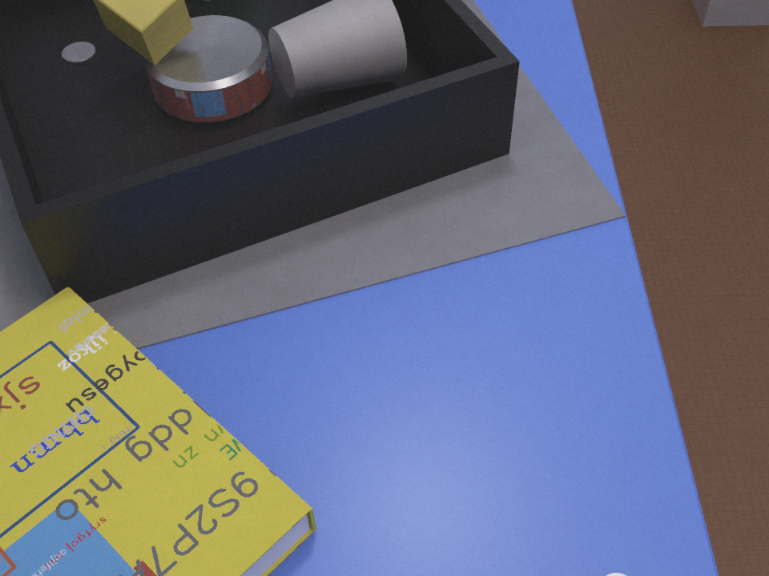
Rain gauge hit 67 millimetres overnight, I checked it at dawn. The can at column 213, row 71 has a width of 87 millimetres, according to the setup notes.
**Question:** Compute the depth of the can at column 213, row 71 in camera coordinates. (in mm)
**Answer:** ~649 millimetres

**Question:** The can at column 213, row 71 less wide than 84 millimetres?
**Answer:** no

